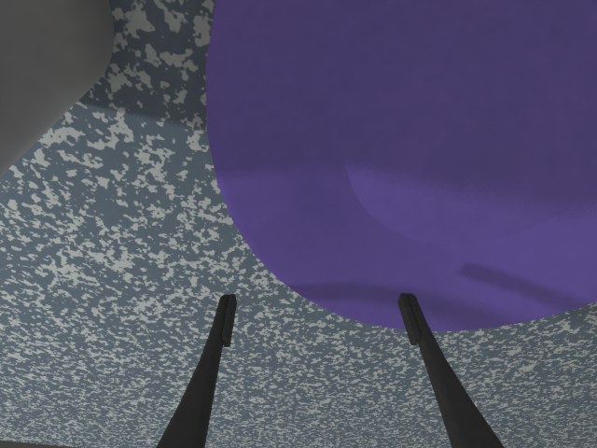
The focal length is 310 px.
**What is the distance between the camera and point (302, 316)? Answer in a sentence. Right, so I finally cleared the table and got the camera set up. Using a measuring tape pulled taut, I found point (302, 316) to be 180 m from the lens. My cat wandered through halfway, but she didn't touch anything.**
Roughly 183 mm. The 180 m figure must have the wrong number or unit.

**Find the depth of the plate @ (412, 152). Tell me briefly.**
111 mm from the camera.

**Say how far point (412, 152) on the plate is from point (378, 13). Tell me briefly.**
Looks like 46 mm.

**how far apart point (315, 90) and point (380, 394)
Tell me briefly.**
About 251 mm apart.

